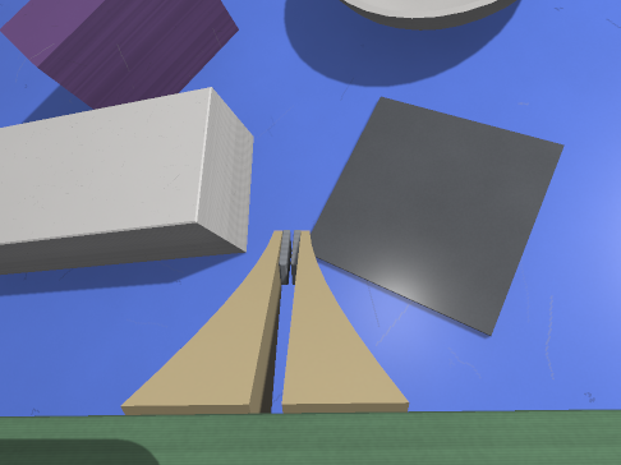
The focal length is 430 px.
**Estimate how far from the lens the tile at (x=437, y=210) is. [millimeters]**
157 mm.

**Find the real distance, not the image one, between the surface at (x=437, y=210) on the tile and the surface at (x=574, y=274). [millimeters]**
49 mm.

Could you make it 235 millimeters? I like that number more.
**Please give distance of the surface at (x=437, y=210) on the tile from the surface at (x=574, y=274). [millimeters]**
49 mm.

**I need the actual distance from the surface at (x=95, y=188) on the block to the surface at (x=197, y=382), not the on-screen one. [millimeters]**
112 mm.

